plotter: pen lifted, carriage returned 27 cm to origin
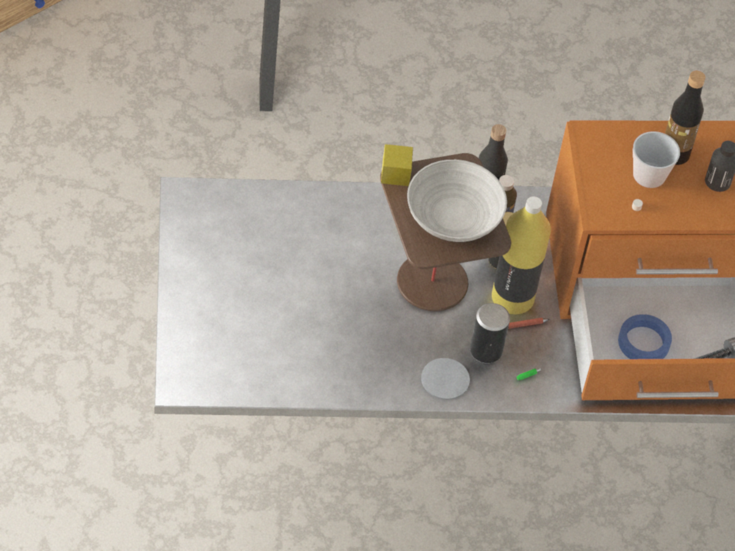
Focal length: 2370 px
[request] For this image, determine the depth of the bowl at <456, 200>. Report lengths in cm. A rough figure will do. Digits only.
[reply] 462
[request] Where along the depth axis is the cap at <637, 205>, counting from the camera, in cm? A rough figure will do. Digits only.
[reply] 458
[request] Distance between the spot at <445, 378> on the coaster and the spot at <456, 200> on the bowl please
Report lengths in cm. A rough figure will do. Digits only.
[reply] 35
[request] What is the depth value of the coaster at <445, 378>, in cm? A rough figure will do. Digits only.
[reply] 467
